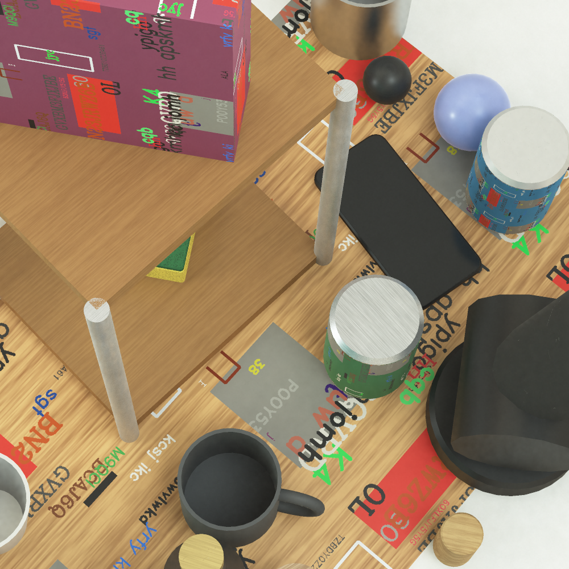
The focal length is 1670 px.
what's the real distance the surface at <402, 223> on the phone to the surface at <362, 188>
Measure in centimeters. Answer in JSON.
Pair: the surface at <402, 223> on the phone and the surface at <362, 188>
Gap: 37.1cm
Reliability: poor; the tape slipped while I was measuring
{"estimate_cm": 4.7}

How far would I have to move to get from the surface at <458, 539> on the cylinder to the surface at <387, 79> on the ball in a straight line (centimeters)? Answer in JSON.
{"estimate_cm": 40.4}

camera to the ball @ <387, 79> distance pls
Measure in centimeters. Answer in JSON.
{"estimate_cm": 144.1}

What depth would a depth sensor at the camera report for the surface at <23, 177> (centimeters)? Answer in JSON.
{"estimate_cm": 109.4}

